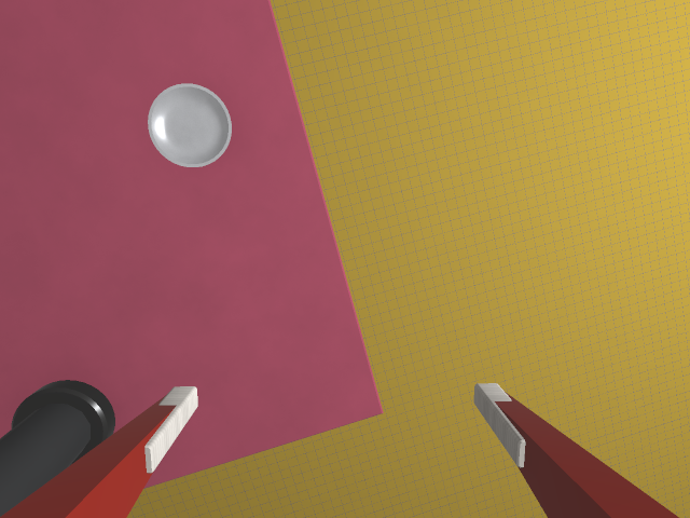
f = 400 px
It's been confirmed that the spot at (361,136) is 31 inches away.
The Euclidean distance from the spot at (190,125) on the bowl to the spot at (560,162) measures 31.2 inches.
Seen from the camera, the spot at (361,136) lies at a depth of 31 inches.
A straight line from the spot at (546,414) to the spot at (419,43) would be 33.7 inches long.
